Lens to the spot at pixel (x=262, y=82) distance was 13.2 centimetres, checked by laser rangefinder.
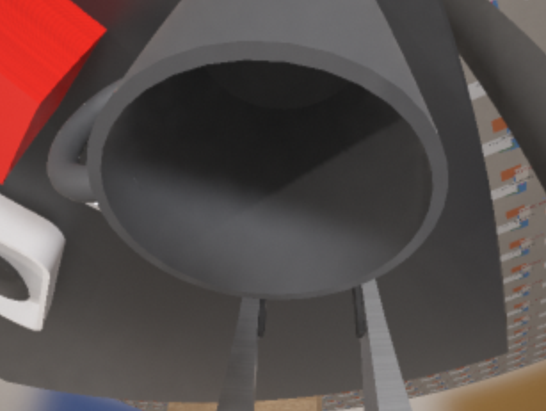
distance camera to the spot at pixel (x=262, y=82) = 13.2 centimetres
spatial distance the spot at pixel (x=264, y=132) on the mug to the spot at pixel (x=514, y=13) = 103.4 centimetres
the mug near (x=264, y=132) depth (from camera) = 13 centimetres
